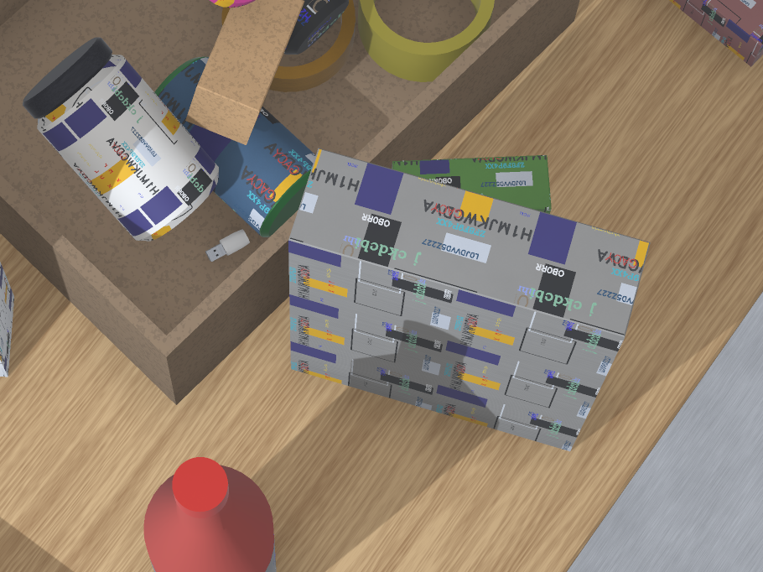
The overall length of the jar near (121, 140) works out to 0.13 m.
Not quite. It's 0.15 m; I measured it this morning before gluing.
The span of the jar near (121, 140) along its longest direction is 0.15 m.
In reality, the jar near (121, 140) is 0.08 m wide.
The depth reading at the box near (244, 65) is 1.7 m.
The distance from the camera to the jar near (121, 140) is 1.69 m.
